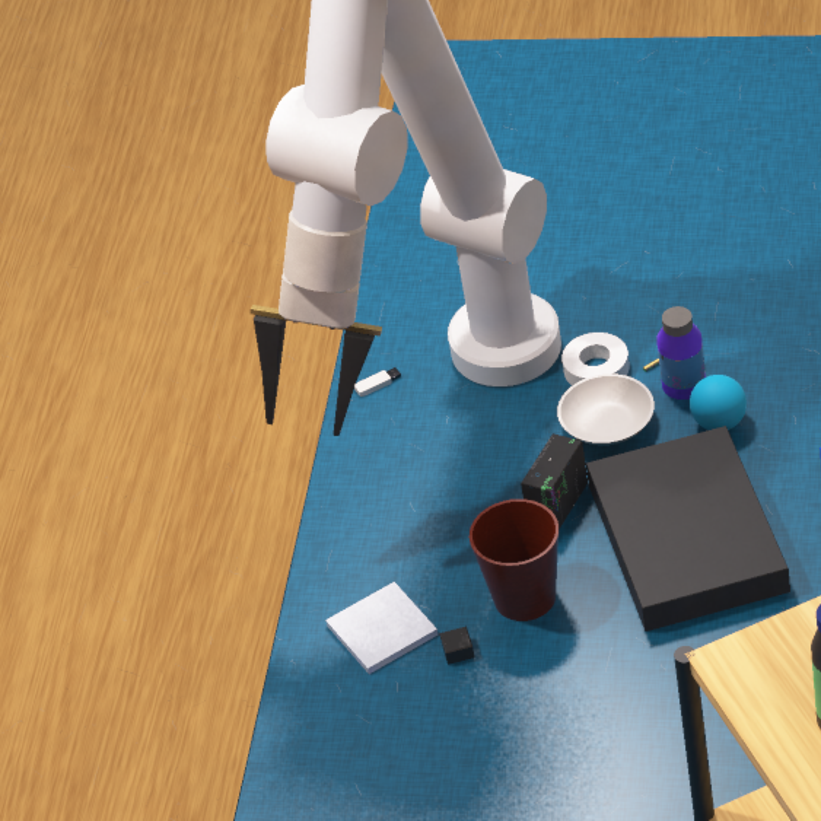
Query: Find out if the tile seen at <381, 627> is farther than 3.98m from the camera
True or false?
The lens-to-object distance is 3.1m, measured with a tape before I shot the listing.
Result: False.
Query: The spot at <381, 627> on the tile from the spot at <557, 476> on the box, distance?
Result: Approximately 0.22m.
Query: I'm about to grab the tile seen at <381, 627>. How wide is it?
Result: Approximately 0.08m.
